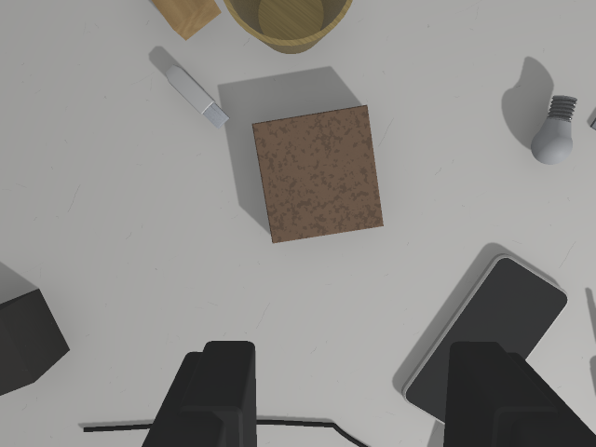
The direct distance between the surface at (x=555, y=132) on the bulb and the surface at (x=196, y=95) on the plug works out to 25.6 cm.
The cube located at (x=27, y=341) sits 36.1 cm from the camera.
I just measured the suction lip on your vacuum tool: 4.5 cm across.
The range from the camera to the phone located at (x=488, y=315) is 39.2 cm.
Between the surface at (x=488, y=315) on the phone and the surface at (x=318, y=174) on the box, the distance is 17.4 cm.
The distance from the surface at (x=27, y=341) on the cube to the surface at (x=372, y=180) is 27.3 cm.
